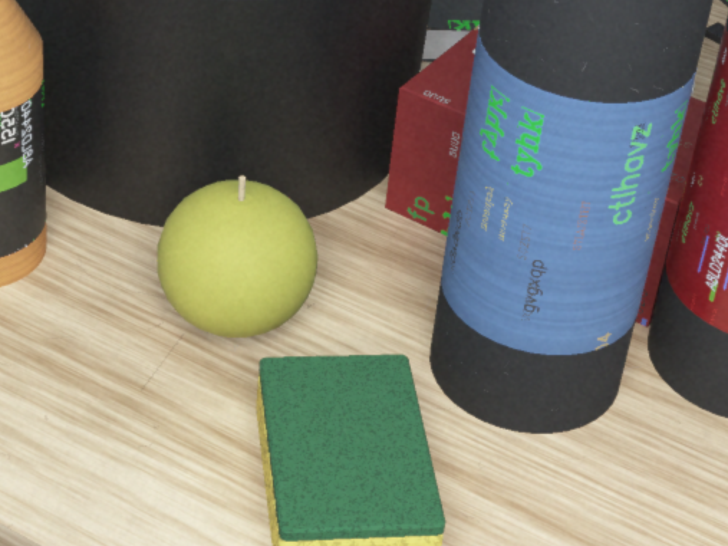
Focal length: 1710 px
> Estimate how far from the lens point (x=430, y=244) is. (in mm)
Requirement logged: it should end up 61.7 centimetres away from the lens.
The z-distance from the camera to point (x=430, y=244) is 734 millimetres.
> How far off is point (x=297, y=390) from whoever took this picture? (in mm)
The scene depth at point (x=297, y=390) is 618 millimetres.
